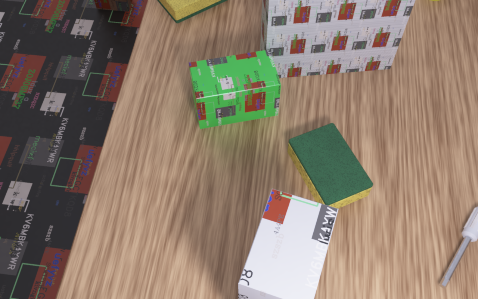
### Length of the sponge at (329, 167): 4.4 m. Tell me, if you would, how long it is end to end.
I think there's been a mix-up: it looks like 4.4 inches, not 4.4 m.

